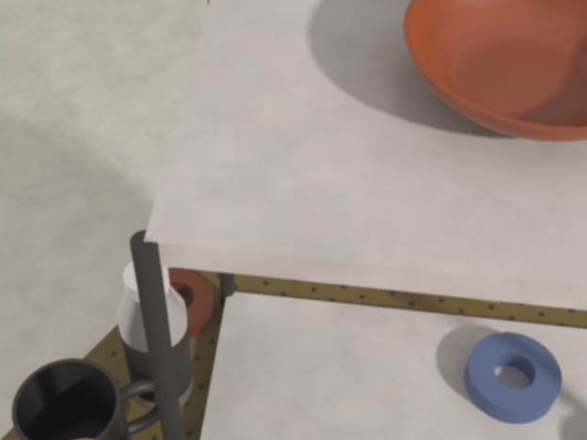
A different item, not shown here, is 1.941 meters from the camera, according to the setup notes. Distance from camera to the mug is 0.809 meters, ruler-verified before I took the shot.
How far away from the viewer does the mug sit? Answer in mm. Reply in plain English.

809 millimeters, as you mentioned.

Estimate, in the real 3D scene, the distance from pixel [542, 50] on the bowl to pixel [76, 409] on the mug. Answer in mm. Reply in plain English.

Straight line: 522 millimeters.

